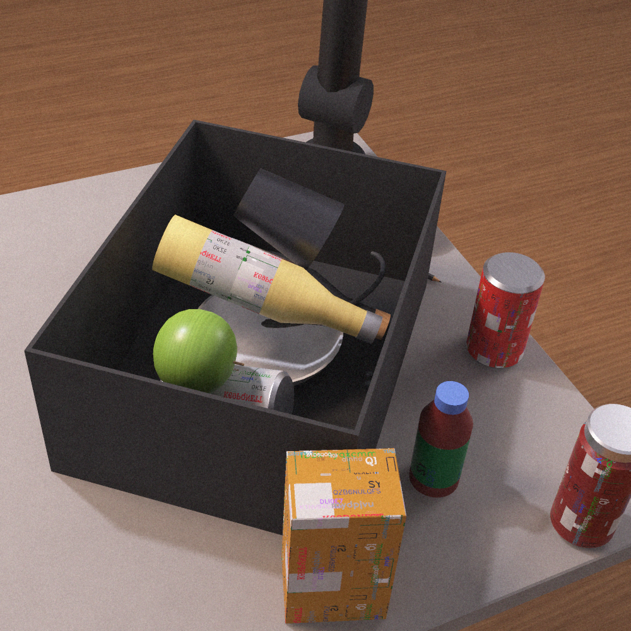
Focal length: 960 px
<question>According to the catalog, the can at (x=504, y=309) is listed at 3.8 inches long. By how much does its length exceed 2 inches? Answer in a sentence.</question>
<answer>That comes to 1.8 inches.</answer>
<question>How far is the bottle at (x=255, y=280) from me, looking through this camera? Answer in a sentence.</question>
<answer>That's 26.7 inches.</answer>
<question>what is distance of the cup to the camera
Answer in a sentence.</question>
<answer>It's 28 inches away.</answer>
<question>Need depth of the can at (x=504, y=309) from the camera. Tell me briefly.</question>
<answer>29.2 inches from the camera.</answer>
